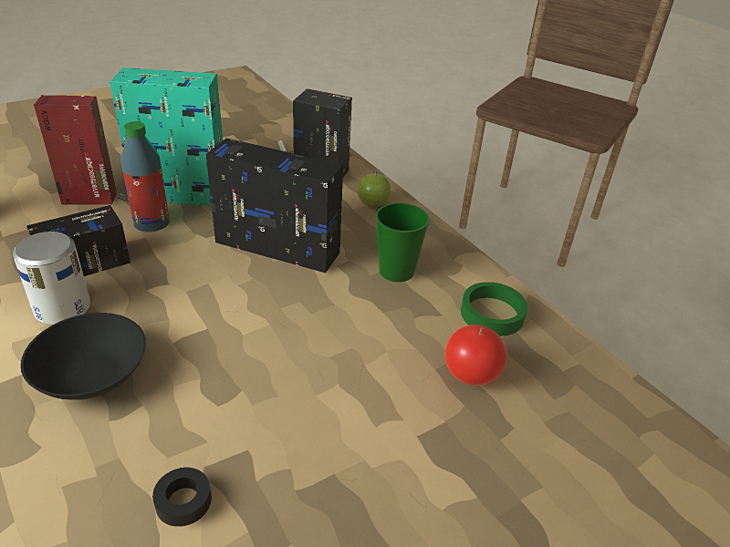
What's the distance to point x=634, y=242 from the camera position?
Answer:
I'd estimate 232.6 centimeters.
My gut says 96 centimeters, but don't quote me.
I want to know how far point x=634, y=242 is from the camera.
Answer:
It's roughly 232.6 centimeters from the lens.
